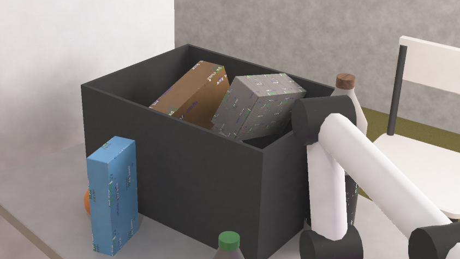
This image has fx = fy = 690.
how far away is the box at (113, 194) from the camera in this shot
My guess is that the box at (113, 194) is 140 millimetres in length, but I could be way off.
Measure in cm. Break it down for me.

Physical size ≈ 19.4 cm
Opposite edges: (110, 139), (114, 254)
Size in pixels = √((114 − 110)² + (254 − 139)²) = 115 px
Distance = focal length × physical size ÷ size in pixels = 690 × 19.4 ÷ 115 = 116.4 cm
